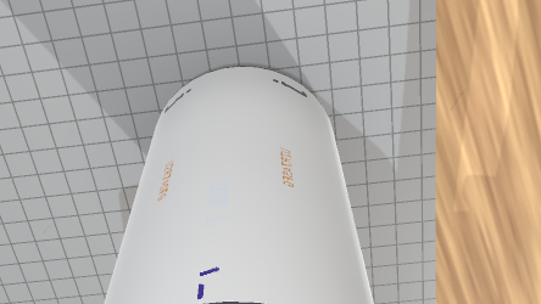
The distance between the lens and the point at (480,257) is 26.7 cm.
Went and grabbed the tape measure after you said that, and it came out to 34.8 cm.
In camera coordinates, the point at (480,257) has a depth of 34.8 cm.
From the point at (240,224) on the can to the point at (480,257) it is 21.2 cm.
